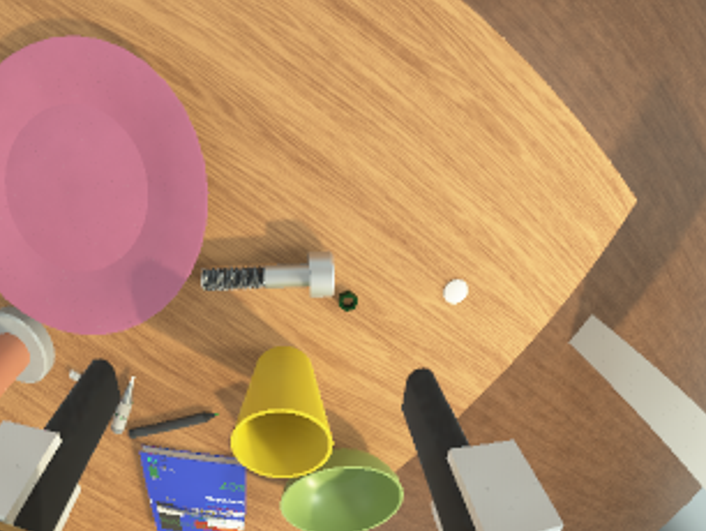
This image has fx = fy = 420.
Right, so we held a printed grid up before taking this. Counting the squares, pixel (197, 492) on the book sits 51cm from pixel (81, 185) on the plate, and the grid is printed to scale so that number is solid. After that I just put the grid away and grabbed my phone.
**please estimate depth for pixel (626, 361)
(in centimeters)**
166.6cm.

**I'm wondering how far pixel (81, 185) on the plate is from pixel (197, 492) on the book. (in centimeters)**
51cm.

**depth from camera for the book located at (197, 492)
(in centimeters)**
58.3cm.

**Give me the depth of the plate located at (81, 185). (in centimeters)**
40.3cm.

